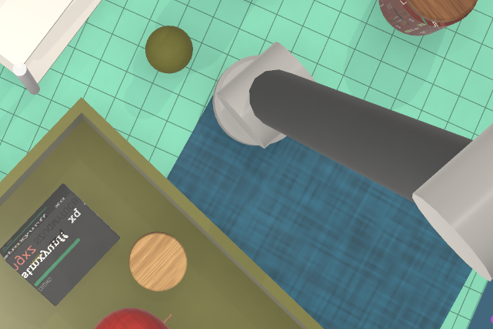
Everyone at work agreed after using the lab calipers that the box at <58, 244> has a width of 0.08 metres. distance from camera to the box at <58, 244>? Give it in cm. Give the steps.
Physical span ≈ 8.0 cm (given)
Opposite edges: (26, 279), (91, 210)
Apparent span = sqrt((91 - 26)^2 + (279 - 210)^2) = 95 px
Focal length ≈ 1730 px
Distance from the camera = focal length * physical span / apparent span = 1730 * 8.0 / 95 = 145.7 cm
